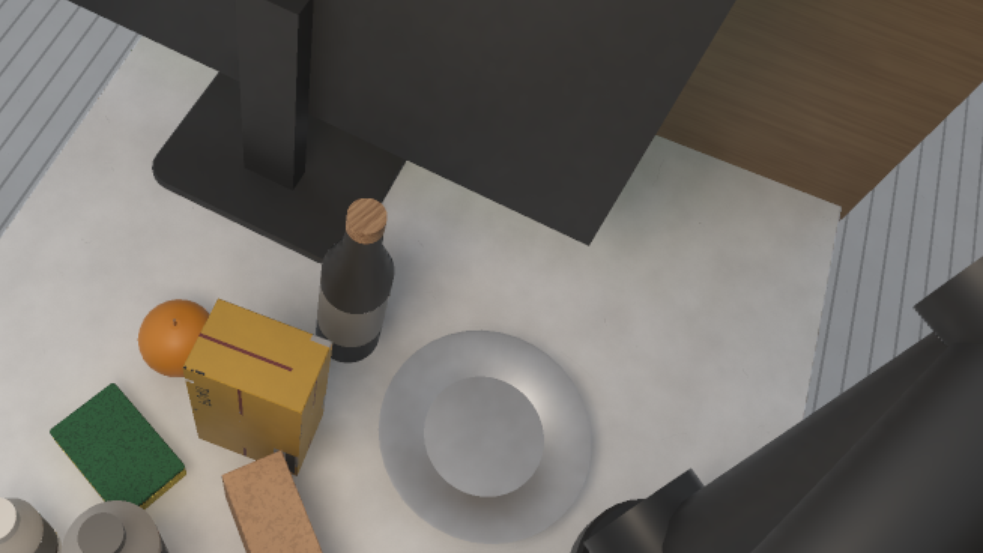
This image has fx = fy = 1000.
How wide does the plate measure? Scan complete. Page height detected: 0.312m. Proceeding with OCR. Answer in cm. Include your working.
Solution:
Distance ≈ 89.9 cm
Opposite edges: (379, 437), (591, 437)
Size in pixels = 591 - 379 = 212 px
Physical size = distance × size in pixels / focal length = 89.9 × 212 / 1000 = 19.1 cm
